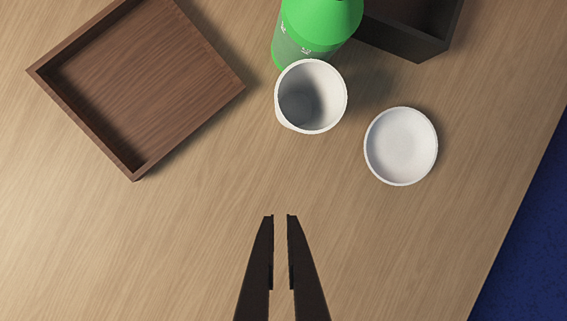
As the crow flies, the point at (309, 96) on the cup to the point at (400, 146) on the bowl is 5.1 inches.
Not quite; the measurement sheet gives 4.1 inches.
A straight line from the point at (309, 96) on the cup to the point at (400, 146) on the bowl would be 4.1 inches long.
